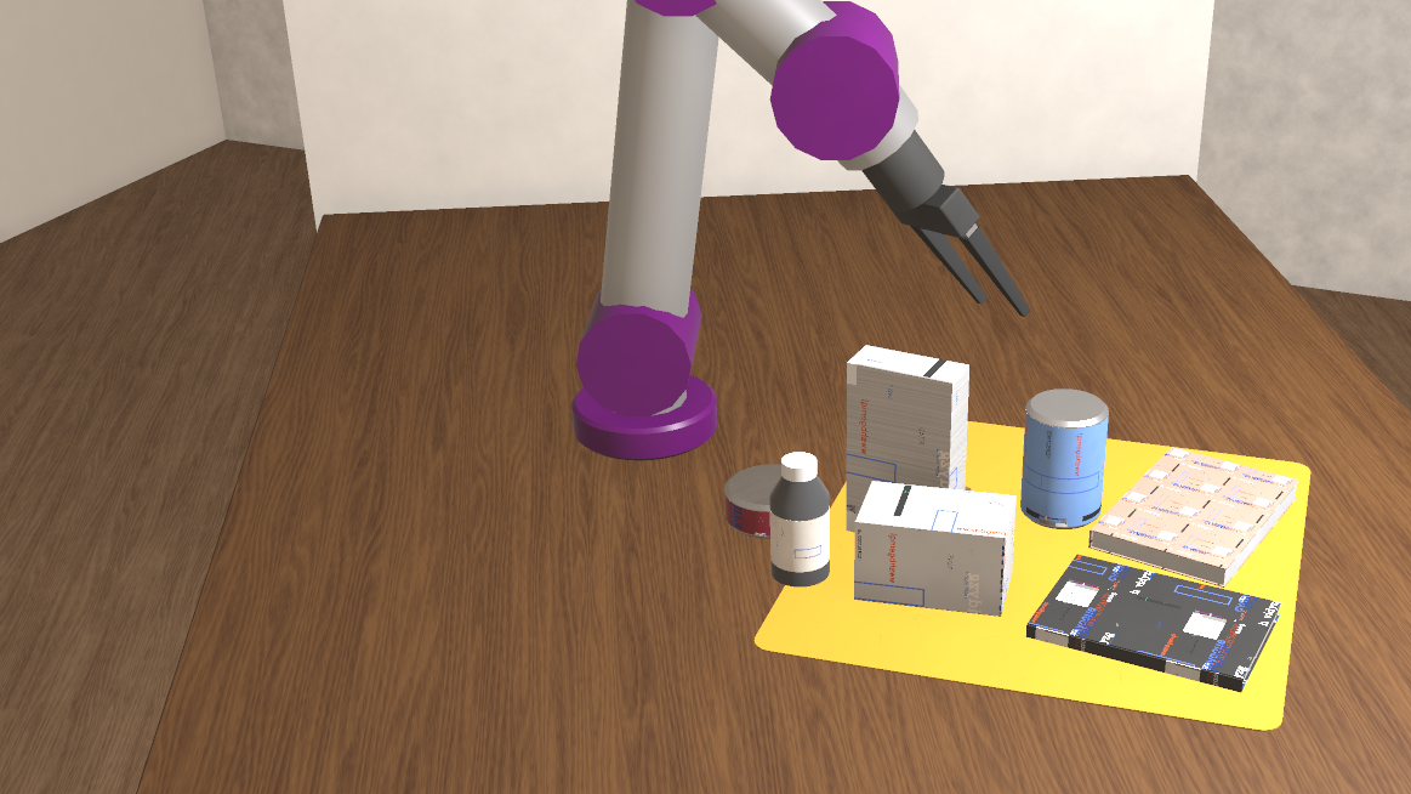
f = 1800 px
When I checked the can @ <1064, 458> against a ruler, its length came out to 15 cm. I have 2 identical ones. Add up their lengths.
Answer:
30 cm
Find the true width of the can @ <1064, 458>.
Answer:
approximately 9 cm
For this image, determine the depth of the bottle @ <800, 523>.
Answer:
approximately 181 cm
